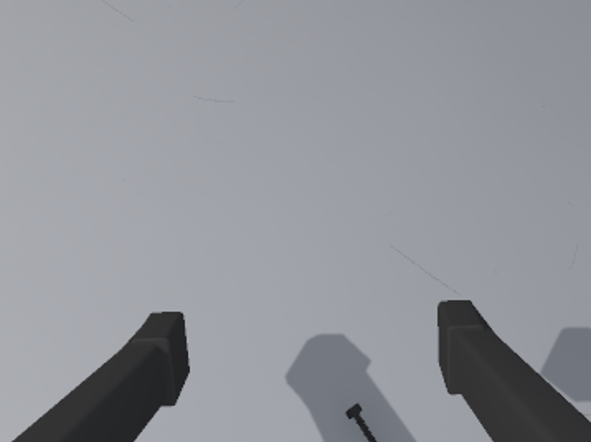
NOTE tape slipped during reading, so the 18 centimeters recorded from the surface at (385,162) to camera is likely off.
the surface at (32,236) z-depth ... 23 centimeters
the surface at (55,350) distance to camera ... 21 centimeters
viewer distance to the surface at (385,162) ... 24 centimeters
